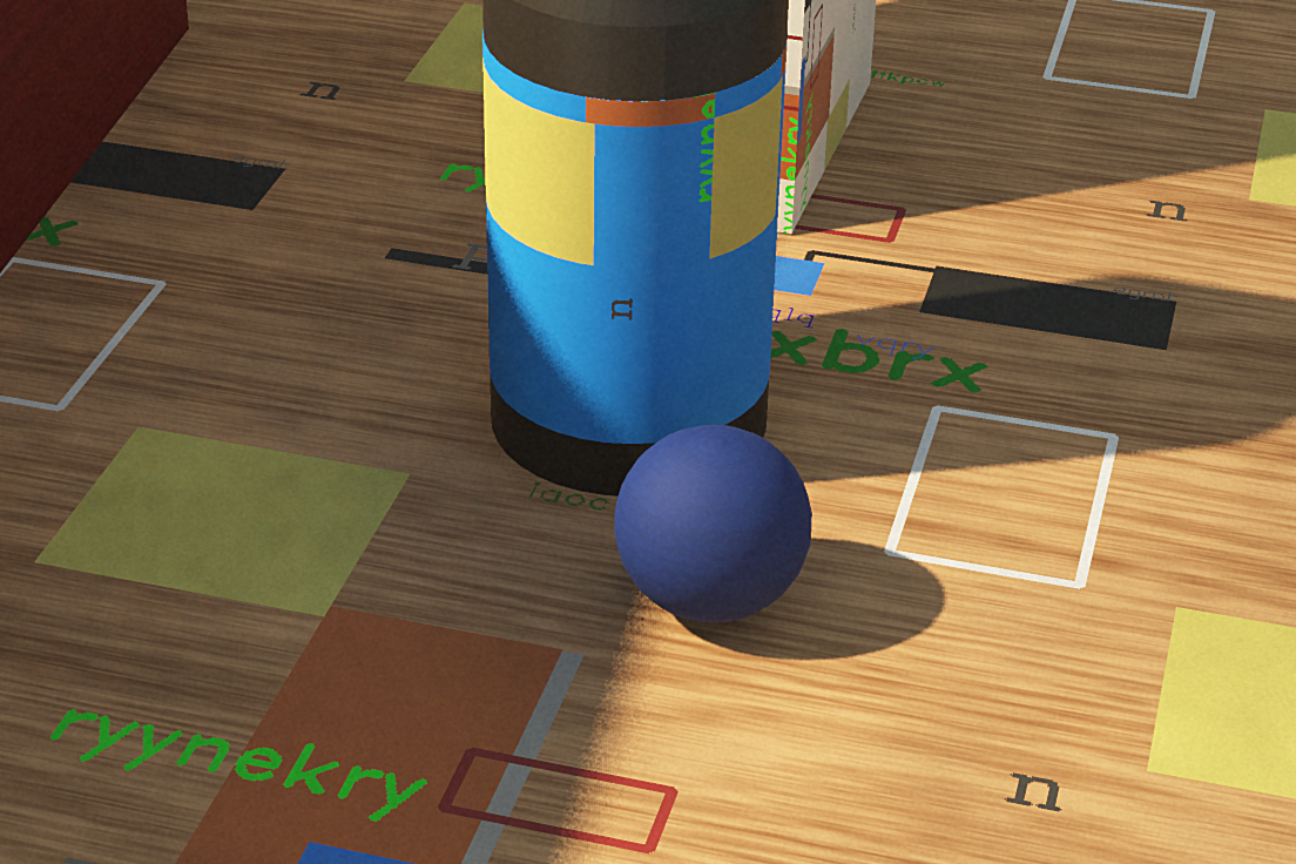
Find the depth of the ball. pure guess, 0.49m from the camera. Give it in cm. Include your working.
Actual size ≈ 4.1 cm
Edges: (616, 517), (810, 530)
Size in pixels = sqrt((810 - 616)^2 + (530 - 517)^2) = 194 px
Focal length ≈ 2650 px
Depth = focal length * actual size / size in pixels = 2650 * 4.1 / 194 = 56.0 cm
